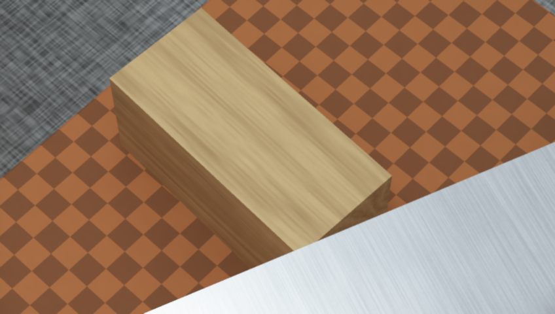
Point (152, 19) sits 76 in from the camera.
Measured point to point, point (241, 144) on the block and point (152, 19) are 50 in apart.
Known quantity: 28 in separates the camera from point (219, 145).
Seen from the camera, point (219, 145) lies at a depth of 28 in.
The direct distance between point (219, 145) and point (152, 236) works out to 3 in.
